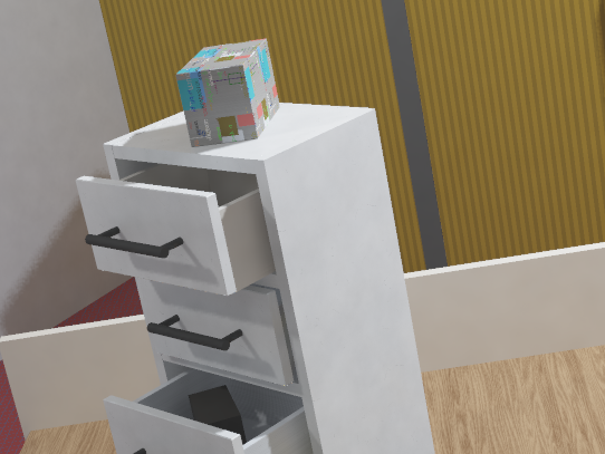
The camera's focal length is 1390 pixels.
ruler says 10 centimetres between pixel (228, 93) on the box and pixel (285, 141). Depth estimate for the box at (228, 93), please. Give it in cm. 181
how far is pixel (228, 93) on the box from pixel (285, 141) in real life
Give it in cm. 10
